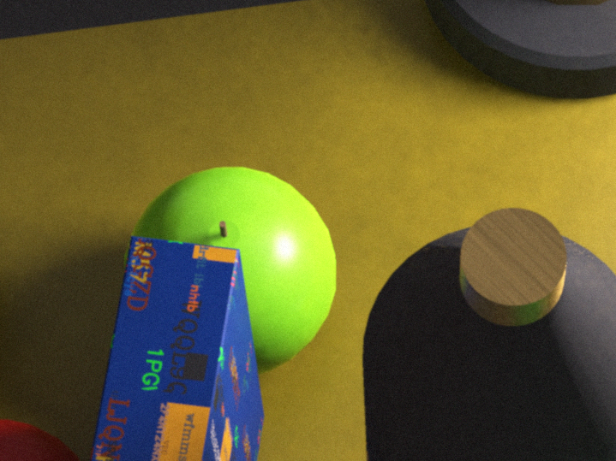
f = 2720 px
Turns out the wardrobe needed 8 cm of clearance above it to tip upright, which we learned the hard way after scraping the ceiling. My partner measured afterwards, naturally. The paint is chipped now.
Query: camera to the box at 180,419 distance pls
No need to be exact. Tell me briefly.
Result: Approximately 90 cm.
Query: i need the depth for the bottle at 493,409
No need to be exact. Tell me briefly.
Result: About 80 cm from the camera.
